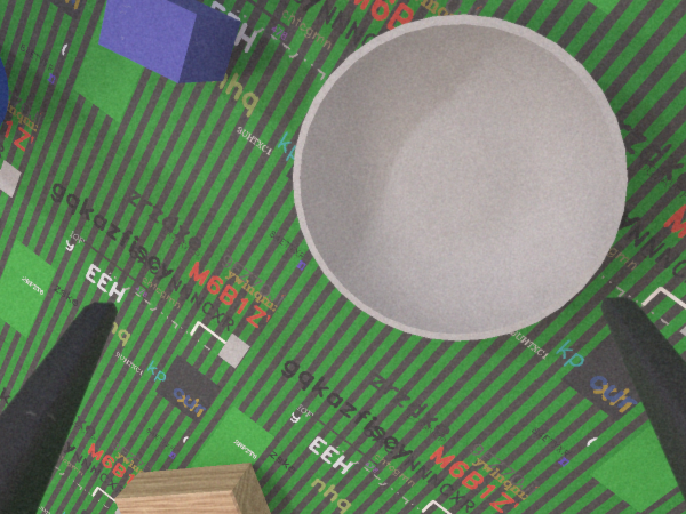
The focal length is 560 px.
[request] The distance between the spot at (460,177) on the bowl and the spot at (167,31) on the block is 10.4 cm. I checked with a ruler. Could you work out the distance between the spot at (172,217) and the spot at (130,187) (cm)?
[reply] 2.1 cm
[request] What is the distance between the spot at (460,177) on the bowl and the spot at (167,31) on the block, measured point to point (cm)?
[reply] 10.4 cm
